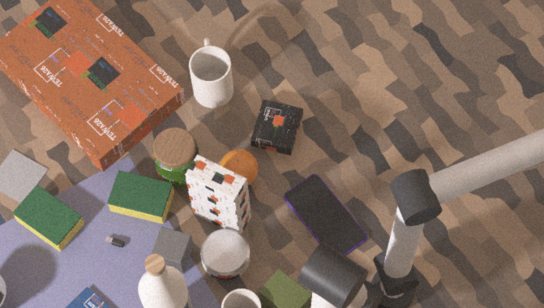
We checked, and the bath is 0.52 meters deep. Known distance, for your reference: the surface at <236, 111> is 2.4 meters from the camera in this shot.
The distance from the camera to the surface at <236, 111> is 2.4 meters.
